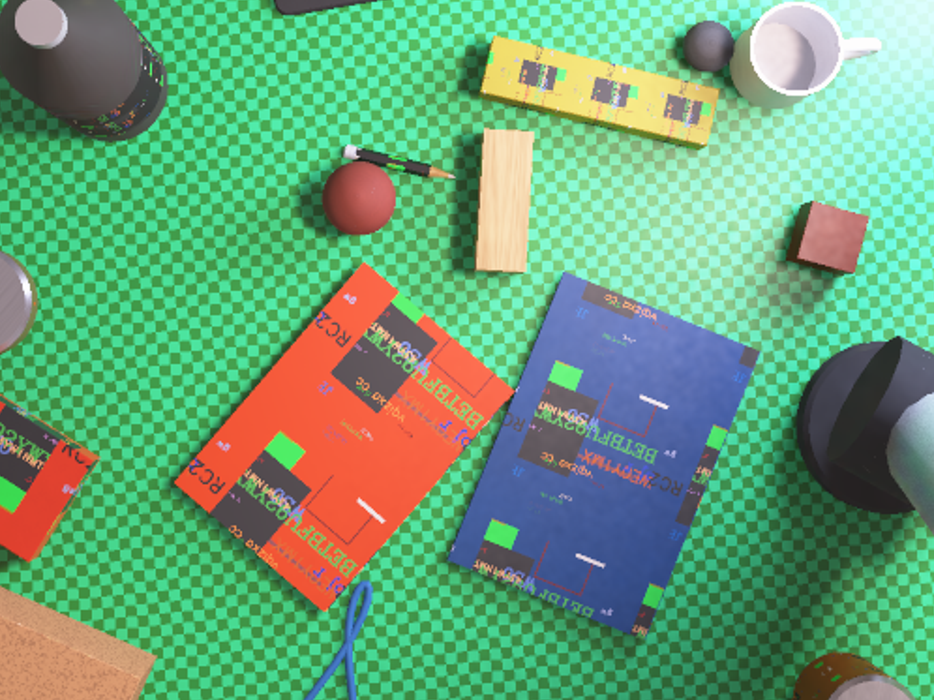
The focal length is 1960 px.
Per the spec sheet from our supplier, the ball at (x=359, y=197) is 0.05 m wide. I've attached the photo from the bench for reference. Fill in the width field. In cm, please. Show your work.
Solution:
Physical size = 5.0 cm (given)
Answer: 5.0 cm
